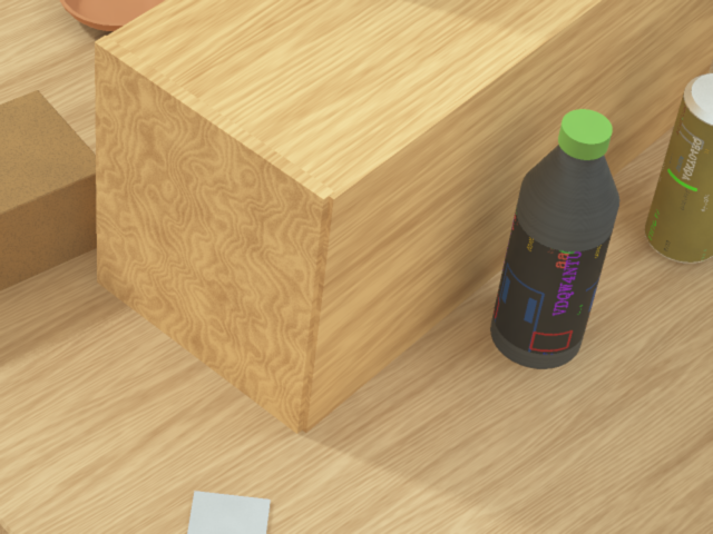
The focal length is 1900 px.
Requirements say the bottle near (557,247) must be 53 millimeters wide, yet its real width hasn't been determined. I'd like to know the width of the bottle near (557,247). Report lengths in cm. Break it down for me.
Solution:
Distance from the camera ≈ 116.4 cm
Opposite edges: (513, 226), (607, 251)
Size in pixels = √((607 - 513)² + (251 - 226)²) = 97 px
True size = distance from the camera · size in pixels / focal length = 116.4 · 97 / 1900 = 5.9 cm
